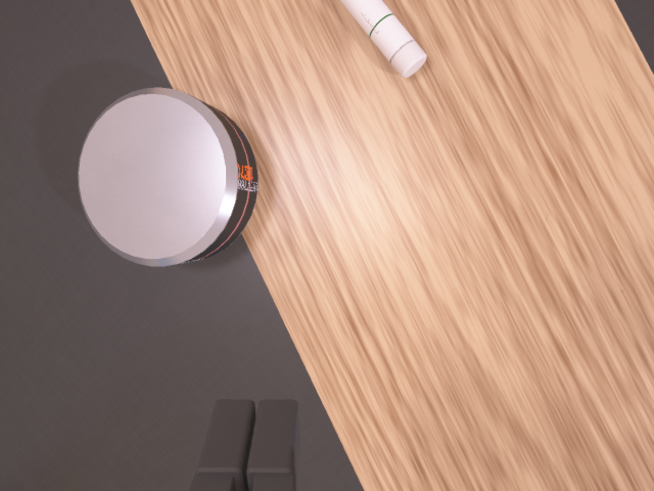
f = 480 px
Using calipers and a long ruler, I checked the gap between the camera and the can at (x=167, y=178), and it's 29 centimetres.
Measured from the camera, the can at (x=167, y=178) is 29 centimetres away.
